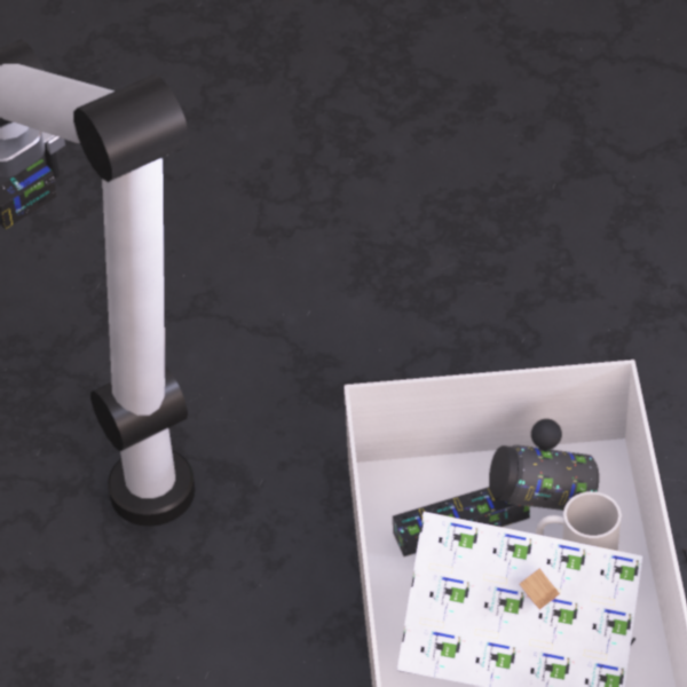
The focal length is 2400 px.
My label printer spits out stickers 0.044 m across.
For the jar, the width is 0.08 m.
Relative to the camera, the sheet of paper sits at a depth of 3.1 m.
